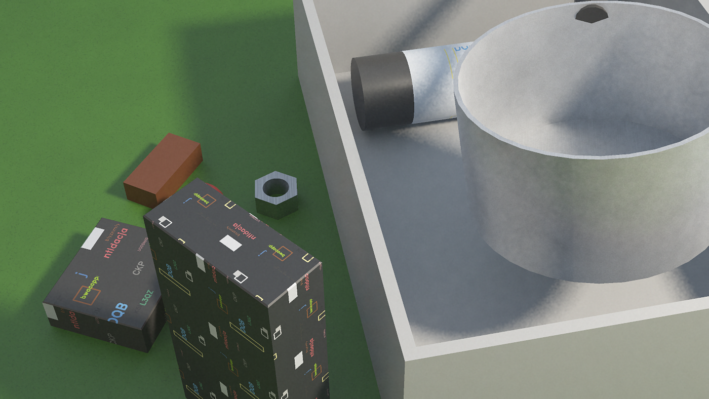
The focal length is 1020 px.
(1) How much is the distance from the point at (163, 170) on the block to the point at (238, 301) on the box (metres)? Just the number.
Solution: 0.3
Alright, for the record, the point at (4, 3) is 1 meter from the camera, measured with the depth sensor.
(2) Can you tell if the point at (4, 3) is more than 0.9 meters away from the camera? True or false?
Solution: True
